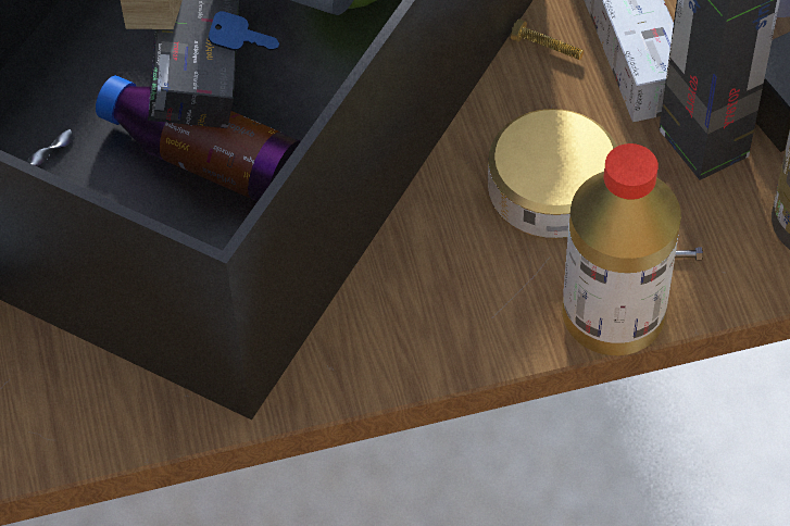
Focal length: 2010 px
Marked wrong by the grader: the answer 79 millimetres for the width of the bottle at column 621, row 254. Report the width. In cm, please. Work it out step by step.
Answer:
Distance from the camera ≈ 118.2 cm
Opposite edges: (568, 241), (674, 257)
Apparent size = √((674 - 568)² + (257 - 241)²) = 107 px
Real size = distance from the camera × apparent size / focal length = 118.2 × 107 / 2010 = 6.3 cm
